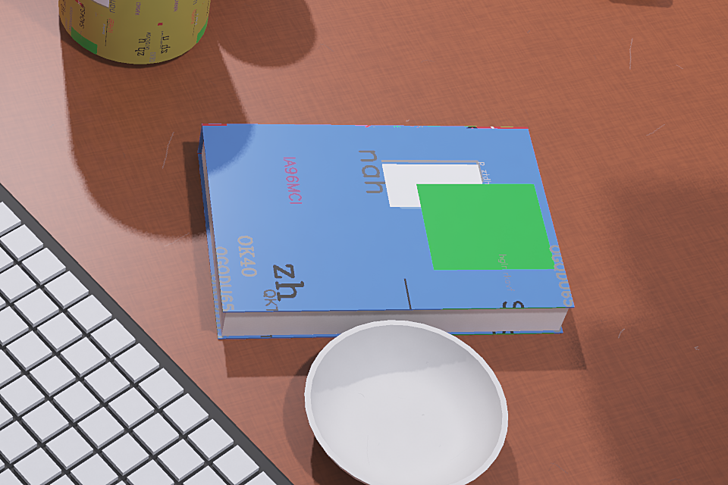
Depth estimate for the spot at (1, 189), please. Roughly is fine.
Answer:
Approx. 93 cm.
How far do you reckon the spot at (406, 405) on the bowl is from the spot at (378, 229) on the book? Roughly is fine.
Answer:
Approx. 10 cm.
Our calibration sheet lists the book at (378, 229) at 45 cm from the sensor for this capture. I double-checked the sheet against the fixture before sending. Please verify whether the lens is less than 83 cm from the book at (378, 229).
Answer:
Yes.
